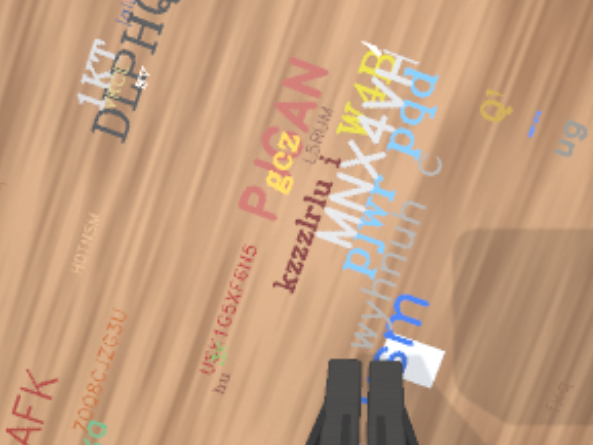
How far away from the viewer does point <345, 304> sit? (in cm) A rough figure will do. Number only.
13
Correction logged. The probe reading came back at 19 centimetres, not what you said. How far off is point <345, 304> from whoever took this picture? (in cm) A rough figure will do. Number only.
19
